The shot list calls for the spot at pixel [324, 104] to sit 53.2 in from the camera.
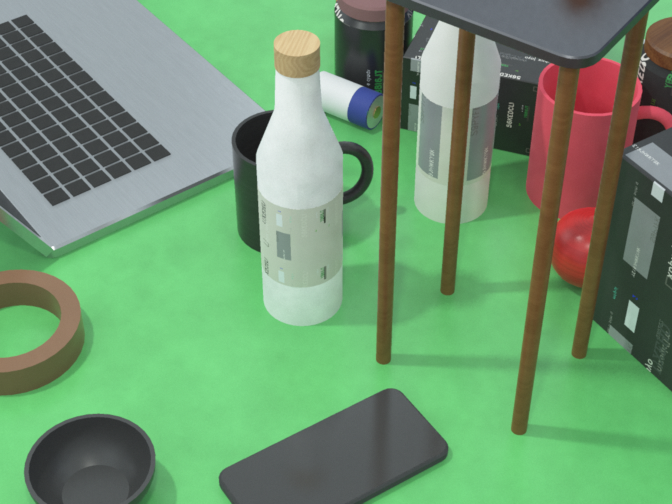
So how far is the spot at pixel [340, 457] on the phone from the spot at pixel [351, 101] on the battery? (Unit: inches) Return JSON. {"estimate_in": 14.6}
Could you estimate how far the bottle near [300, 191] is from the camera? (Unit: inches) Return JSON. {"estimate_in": 36.4}
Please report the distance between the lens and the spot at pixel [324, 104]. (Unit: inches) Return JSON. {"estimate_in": 46.7}
